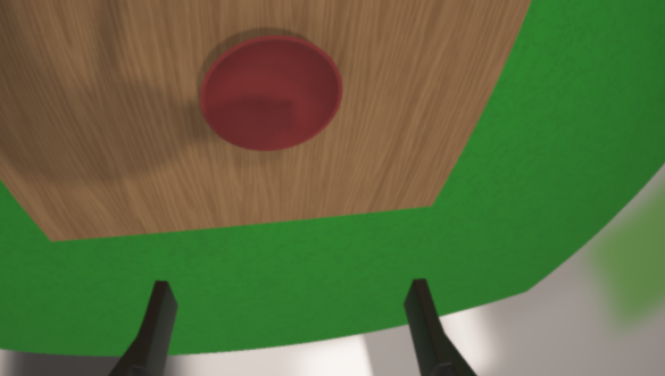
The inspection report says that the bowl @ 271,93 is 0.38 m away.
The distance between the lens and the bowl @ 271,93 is 0.38 m.
